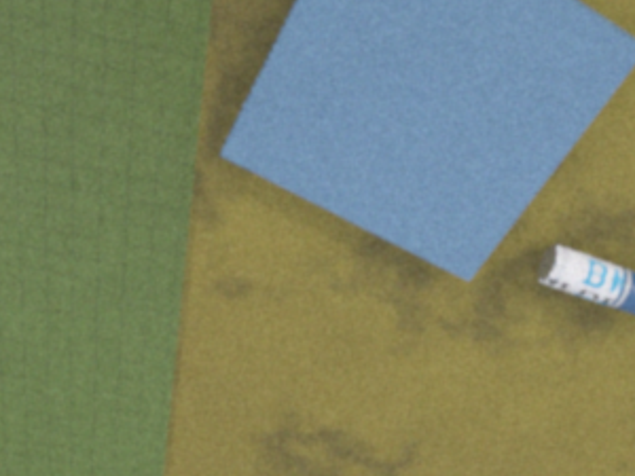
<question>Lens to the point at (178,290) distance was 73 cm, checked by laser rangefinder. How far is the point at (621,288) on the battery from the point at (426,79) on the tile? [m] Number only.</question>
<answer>0.053</answer>
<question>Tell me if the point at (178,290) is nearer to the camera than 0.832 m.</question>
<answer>Yep.</answer>
